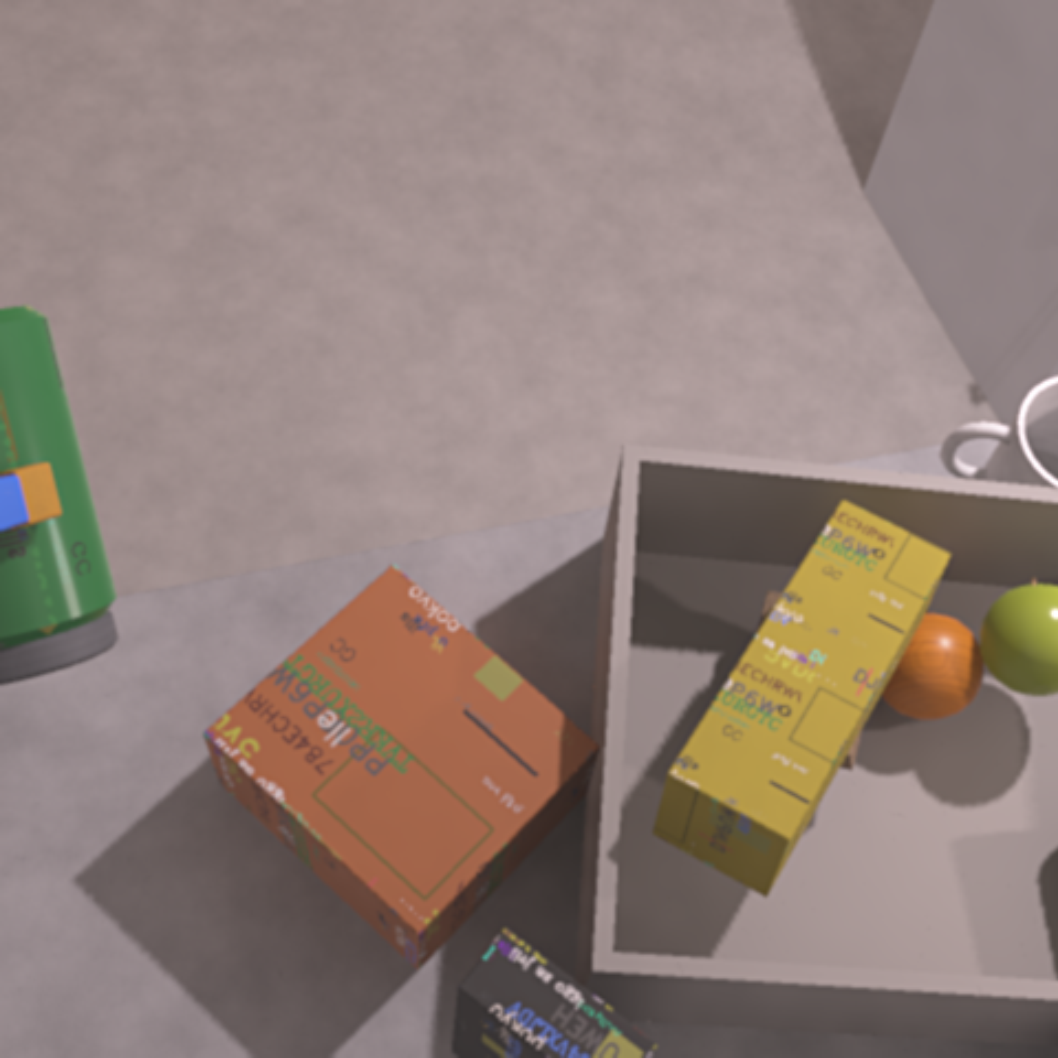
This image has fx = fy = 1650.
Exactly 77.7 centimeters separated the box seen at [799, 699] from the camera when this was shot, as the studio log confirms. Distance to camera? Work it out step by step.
Distance from the camera ≈ 77.7 cm, as given
Answer: 77.7 cm
